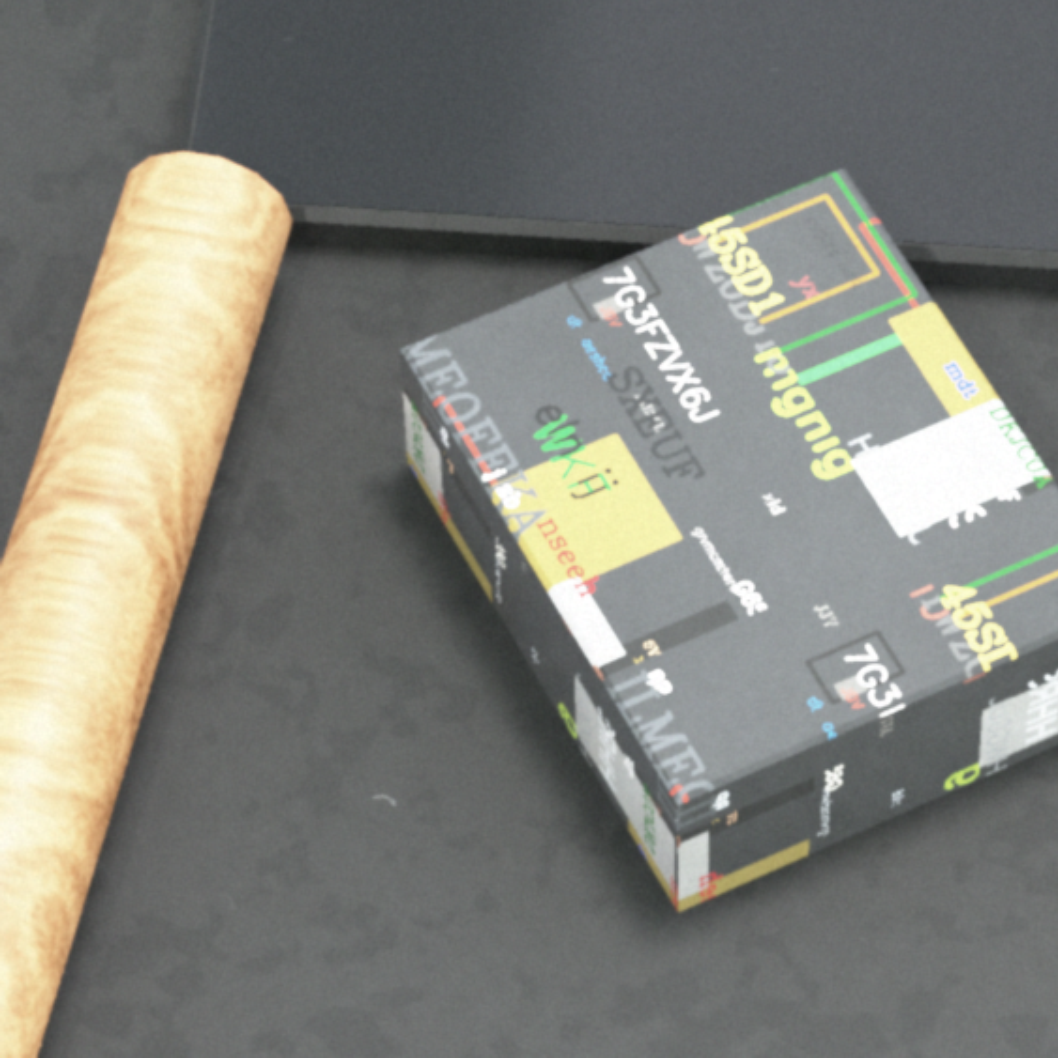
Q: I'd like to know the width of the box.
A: I'd put it at 7.4 cm.
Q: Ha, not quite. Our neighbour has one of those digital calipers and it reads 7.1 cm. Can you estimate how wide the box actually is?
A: No need to estimate: it's 7.1 cm.
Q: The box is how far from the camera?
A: The depth is 81.9 cm.
